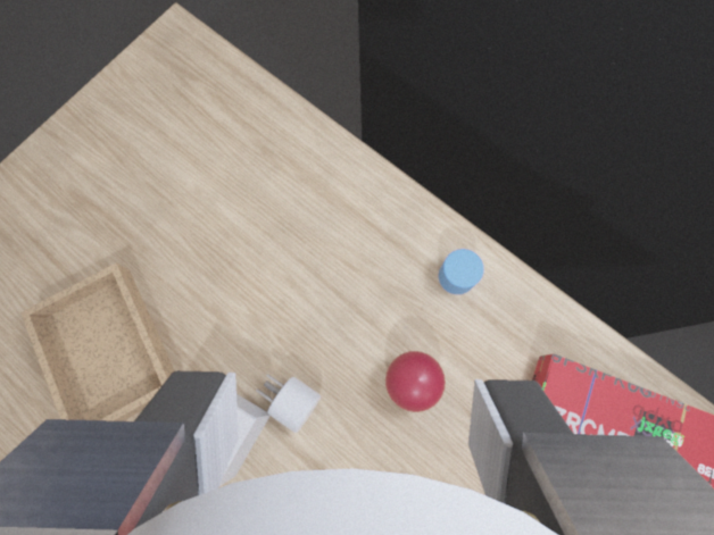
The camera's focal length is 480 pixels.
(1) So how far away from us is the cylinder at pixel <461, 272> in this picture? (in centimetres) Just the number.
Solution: 35.3
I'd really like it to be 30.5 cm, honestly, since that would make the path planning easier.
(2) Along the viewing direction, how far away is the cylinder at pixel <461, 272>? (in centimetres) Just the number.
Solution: 35.3
